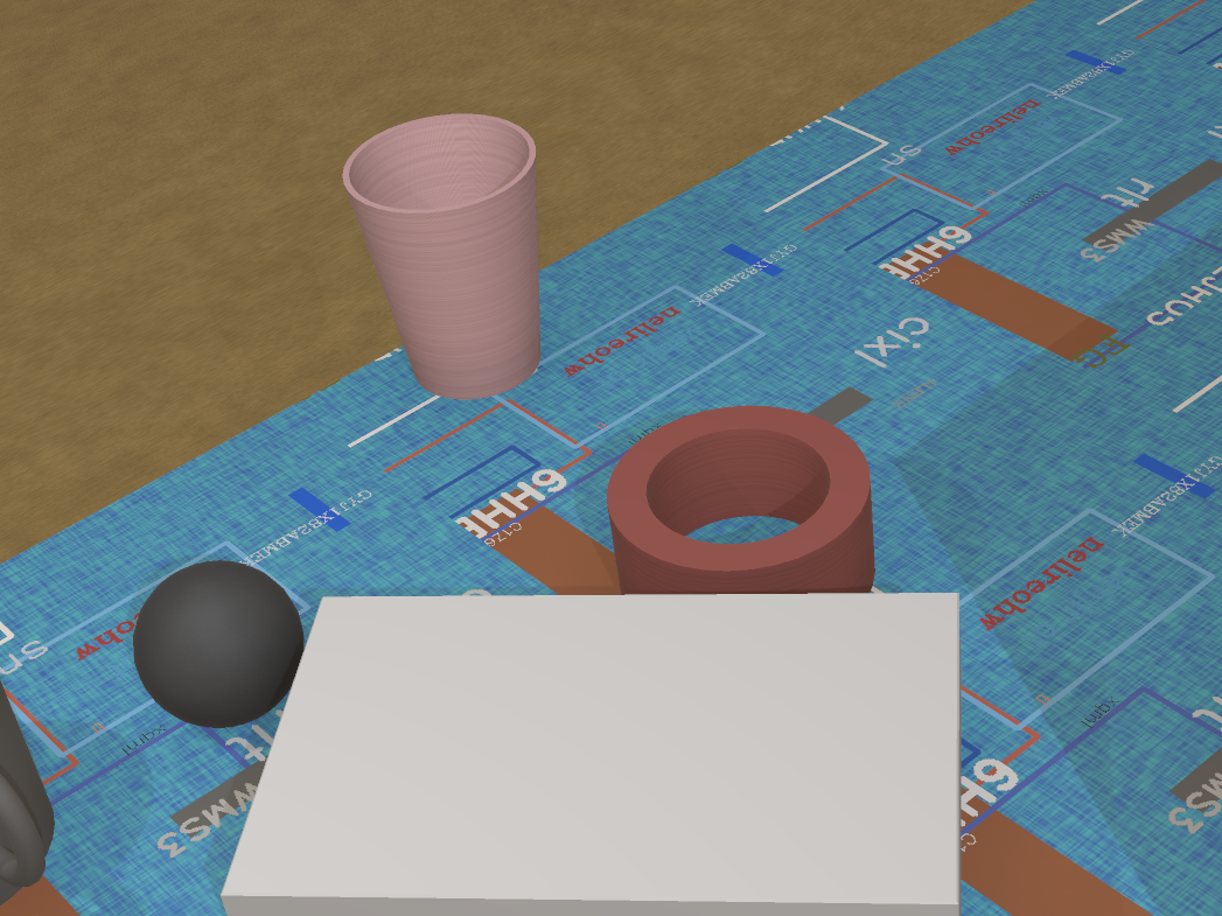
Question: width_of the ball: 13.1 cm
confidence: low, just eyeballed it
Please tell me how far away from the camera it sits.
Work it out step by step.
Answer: Real size ≈ 6.5 cm
Endpoints: (138, 617), (297, 670)
Size in pixels = √((297 - 138)² + (670 - 617)²) = 168 px
Focal length ≈ 2160 px
Depth = focal length × real size / size in pixels = 2160 × 6.5 / 168 = 83.6 cm
